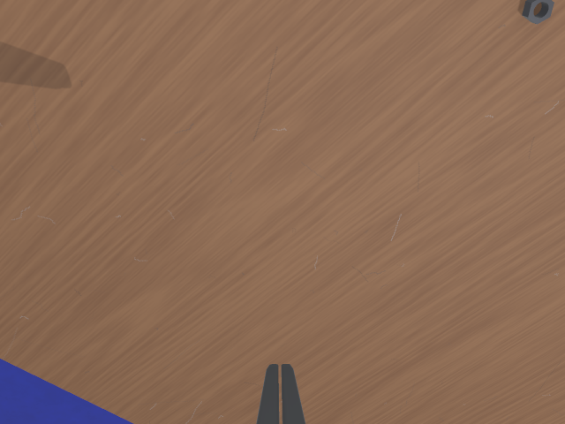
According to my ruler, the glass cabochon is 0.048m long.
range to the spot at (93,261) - 0.24m
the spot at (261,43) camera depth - 0.19m
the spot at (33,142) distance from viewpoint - 0.21m
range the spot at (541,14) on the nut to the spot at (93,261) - 0.24m
